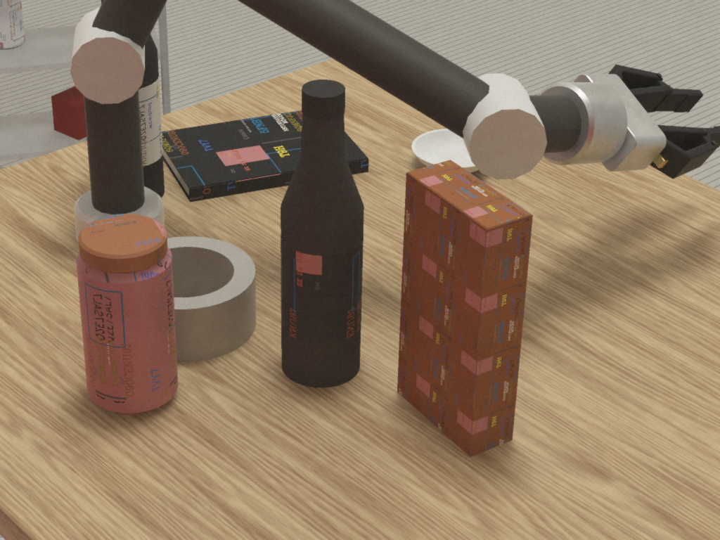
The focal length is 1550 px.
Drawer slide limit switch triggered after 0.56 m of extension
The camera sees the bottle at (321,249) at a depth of 1.096 m.
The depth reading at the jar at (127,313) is 1.072 m.
